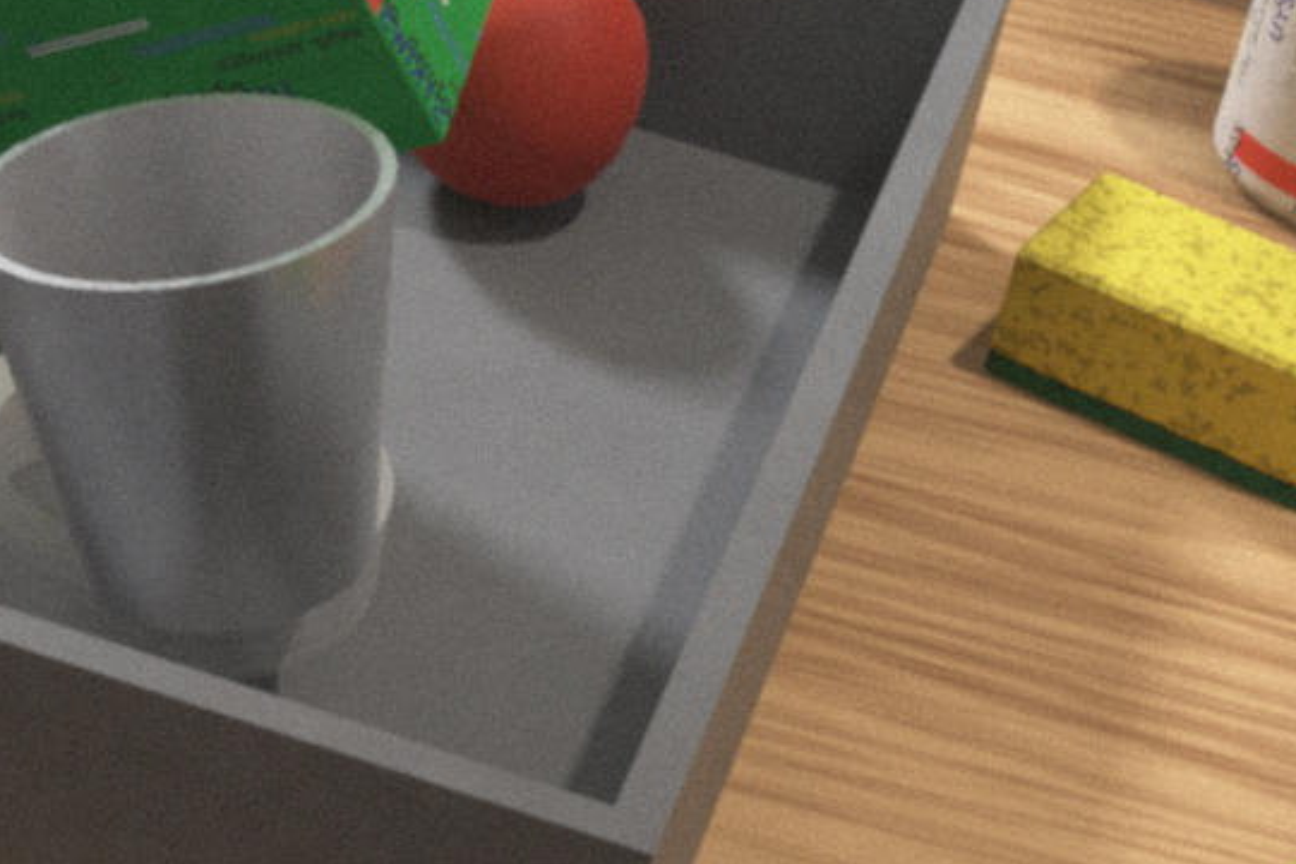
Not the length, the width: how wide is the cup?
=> I'd say 7.3 cm.
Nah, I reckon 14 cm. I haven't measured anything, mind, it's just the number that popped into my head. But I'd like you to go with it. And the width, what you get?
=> Roughly 7.3 cm.
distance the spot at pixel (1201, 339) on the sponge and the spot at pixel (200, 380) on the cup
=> I get 31.1 cm.
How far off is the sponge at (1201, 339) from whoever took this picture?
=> The camera is 96.3 cm from the sponge at (1201, 339).
